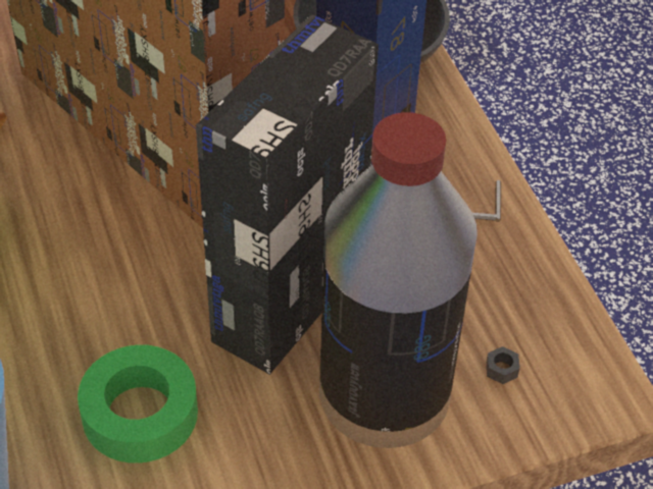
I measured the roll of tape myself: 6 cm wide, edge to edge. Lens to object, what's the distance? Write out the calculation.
Real span ≈ 6.0 cm (from the question)
Edges: (80, 411), (196, 396)
Span in pixels = √((196 - 80)² + (411 - 396)²) = 117 px
Focal length ≈ 1350 px
Depth = focal length × real span / span in pixels = 1350 × 6.0 / 117 = 69.2 cm
